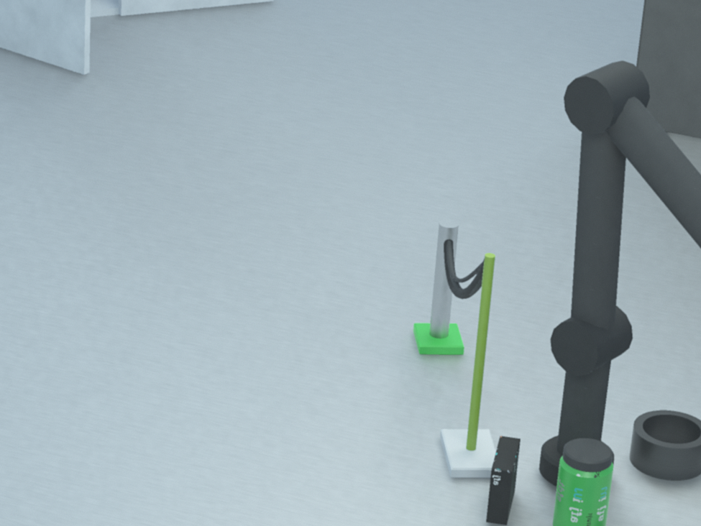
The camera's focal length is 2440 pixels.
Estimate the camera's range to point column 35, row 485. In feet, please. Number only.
9.9
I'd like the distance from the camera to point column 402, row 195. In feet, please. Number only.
12.7
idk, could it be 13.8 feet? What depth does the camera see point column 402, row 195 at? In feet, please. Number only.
12.7
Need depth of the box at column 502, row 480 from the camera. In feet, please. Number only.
9.7
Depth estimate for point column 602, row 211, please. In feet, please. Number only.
9.6
